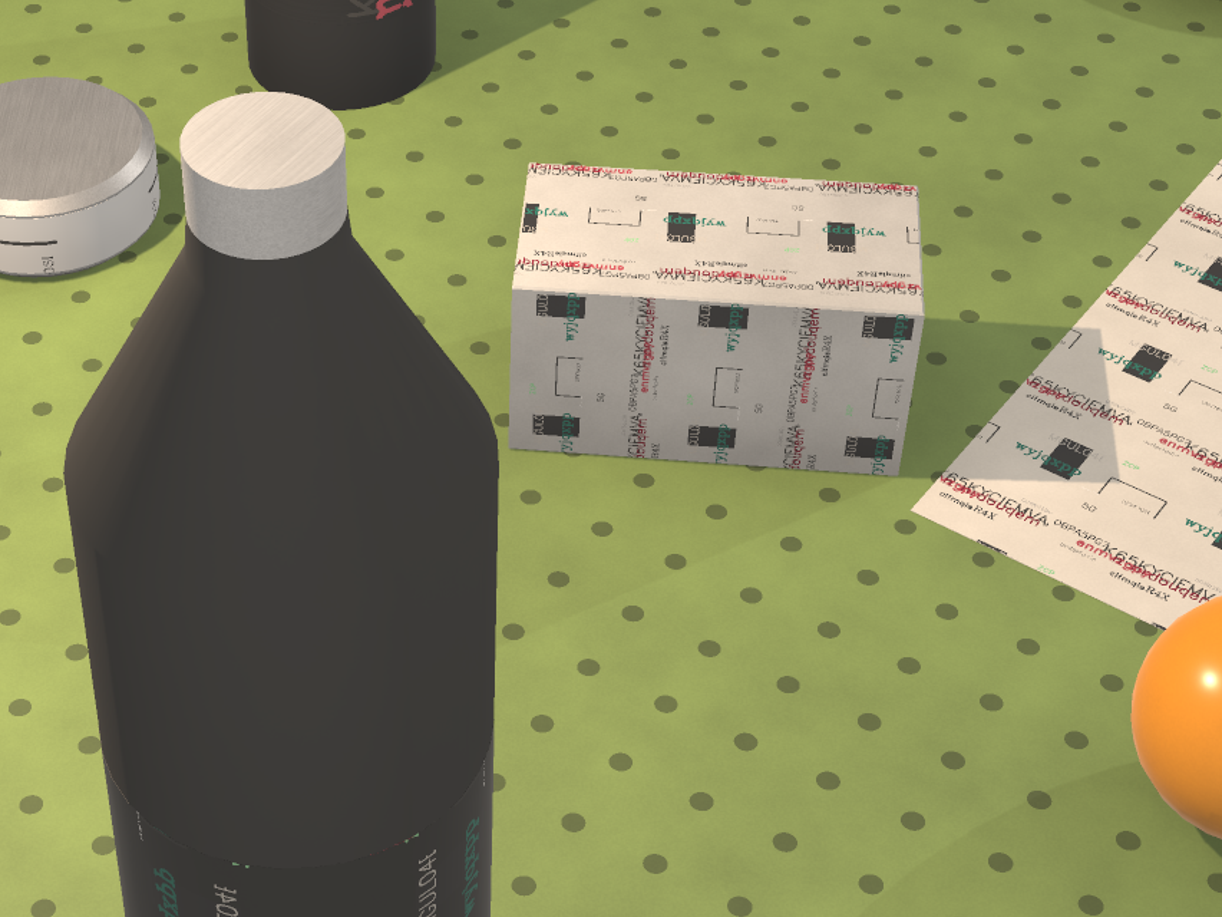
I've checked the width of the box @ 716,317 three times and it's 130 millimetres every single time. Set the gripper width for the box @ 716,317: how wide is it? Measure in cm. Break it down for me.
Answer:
Physical size ≈ 13.0 cm (given)
So the width is 13.0 cm.
